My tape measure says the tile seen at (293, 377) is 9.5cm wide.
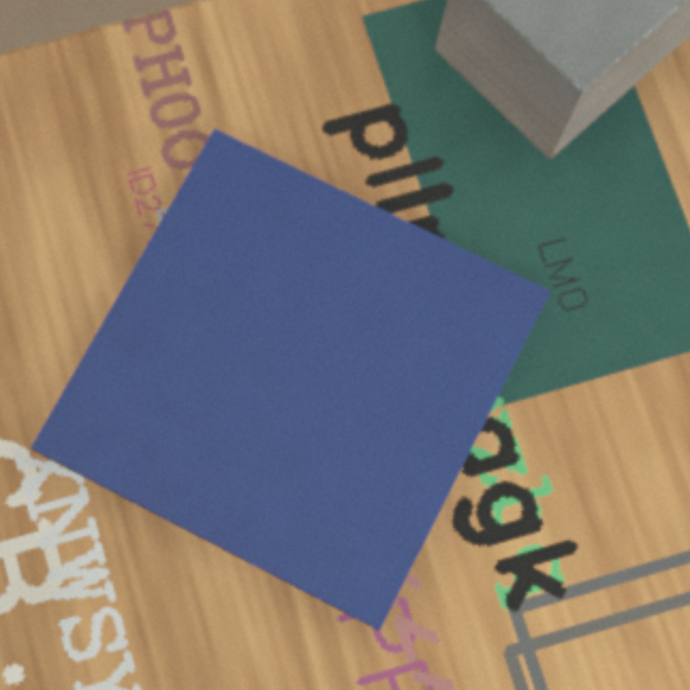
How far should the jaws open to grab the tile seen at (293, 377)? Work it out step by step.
True size = 9.5 cm, as given
So the width is 9.5 cm.
